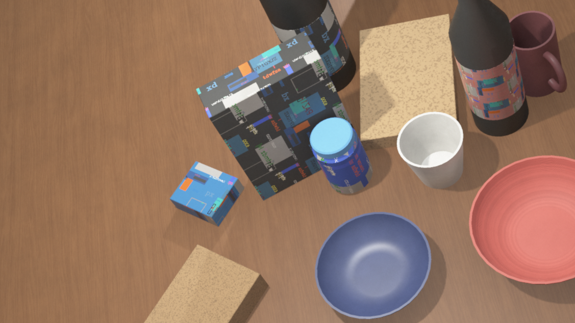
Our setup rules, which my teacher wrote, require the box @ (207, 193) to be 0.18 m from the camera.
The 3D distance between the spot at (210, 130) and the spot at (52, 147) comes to 0.28 m.
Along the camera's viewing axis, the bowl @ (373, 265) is 1.35 m out.
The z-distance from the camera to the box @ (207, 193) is 1.47 m.
